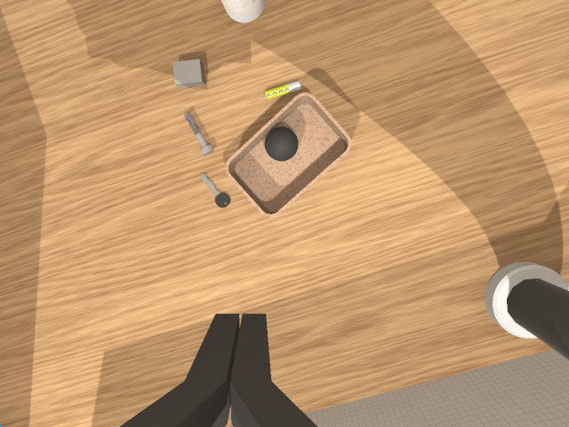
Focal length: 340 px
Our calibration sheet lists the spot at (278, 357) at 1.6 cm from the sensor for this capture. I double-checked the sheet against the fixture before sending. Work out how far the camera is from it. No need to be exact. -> About 44 cm, going by the photo. Is 1.6 cm a typo?
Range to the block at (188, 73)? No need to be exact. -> 40 cm
